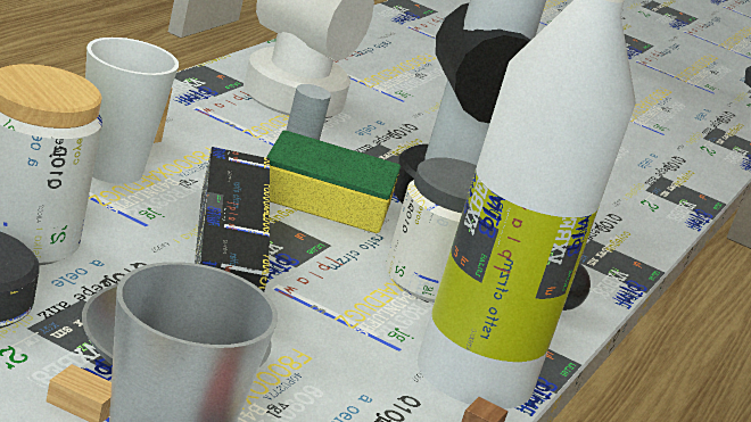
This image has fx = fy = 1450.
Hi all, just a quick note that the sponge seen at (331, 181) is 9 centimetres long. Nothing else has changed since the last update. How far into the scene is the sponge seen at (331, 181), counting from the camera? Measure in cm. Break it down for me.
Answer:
True span = 9.0 cm (as stated)
Opposite edges: (270, 163), (390, 199)
Apparent span = sqrt((390 - 270)^2 + (199 - 163)^2) = 125 px
Distance from the camera = focal length * true span / apparent span = 1450 * 9.0 / 125 = 104.4 cm
